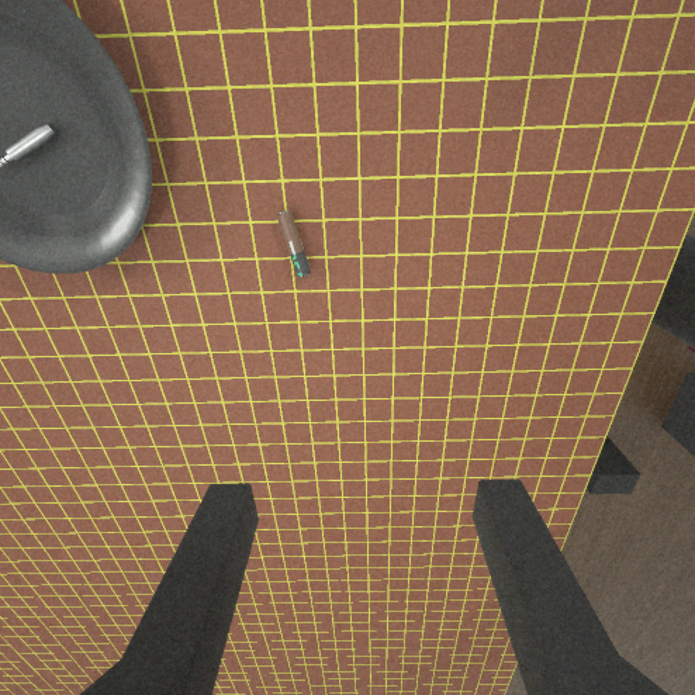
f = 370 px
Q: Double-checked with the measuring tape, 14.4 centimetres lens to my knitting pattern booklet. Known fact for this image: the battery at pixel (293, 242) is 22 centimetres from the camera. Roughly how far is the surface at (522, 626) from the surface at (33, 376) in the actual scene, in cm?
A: approximately 34.1cm
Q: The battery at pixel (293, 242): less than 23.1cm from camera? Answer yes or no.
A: yes
